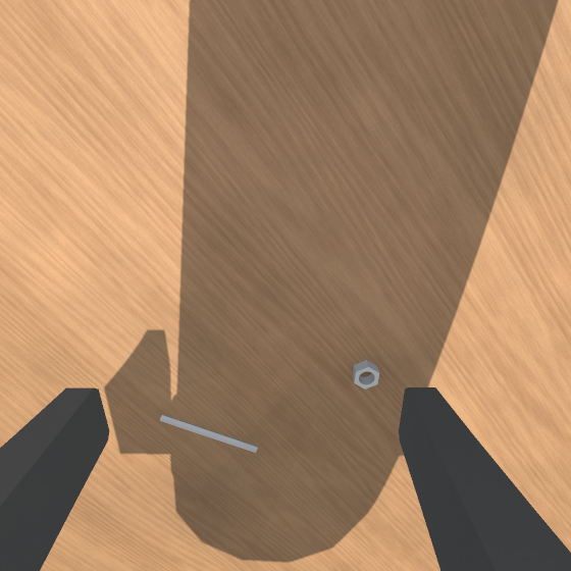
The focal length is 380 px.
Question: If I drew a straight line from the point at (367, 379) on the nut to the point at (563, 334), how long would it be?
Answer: Around 78 mm, point to point.

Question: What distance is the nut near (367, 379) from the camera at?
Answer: It's about 157 mm away.

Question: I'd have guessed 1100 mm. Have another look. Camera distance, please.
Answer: I'd say 157 mm.

